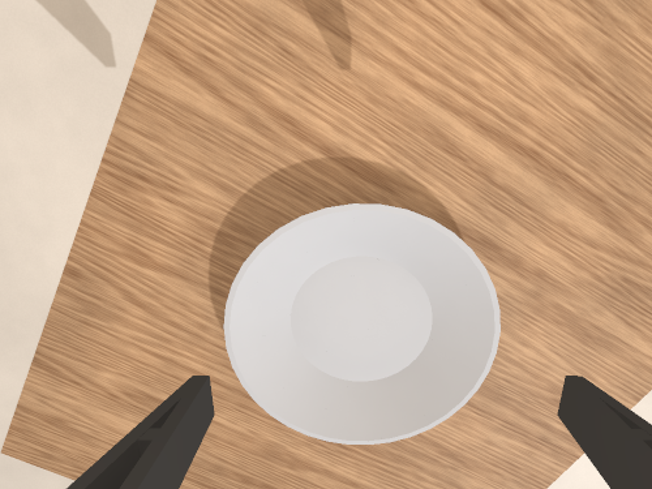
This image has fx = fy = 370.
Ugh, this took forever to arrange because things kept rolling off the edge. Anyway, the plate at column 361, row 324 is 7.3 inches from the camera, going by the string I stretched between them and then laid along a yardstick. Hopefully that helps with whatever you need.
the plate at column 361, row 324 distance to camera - 7.3 inches.
